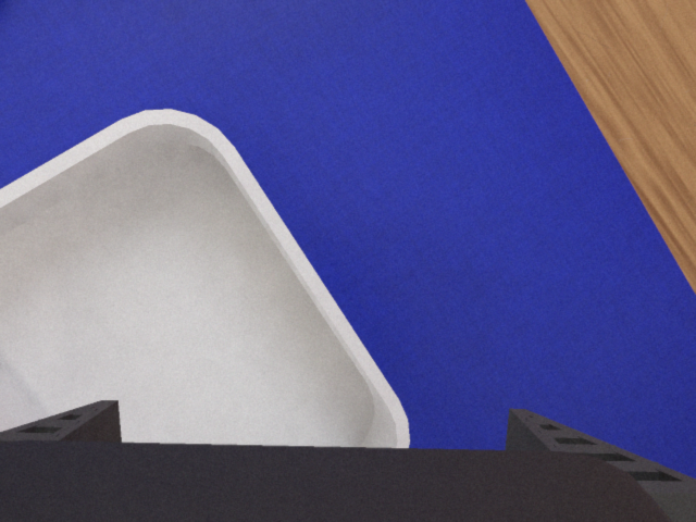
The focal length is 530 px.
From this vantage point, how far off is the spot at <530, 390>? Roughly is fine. Somewhere near 22 cm.
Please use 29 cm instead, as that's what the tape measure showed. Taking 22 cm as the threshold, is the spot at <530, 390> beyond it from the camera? Yes
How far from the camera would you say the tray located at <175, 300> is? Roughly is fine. 25 cm.
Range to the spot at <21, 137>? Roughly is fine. It's 24 cm away.
